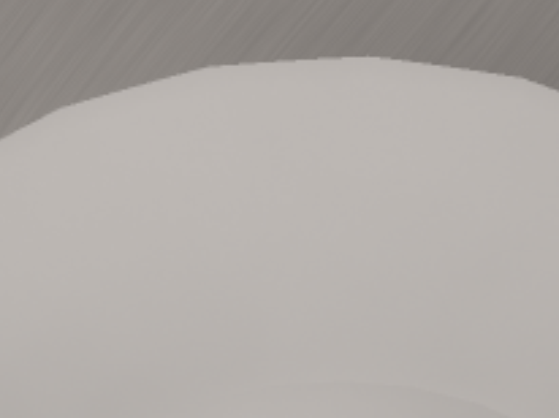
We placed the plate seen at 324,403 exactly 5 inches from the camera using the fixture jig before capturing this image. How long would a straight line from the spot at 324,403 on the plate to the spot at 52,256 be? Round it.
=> 2 inches
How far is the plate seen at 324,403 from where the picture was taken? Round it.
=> 5 inches
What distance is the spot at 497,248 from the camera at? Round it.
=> 4 inches
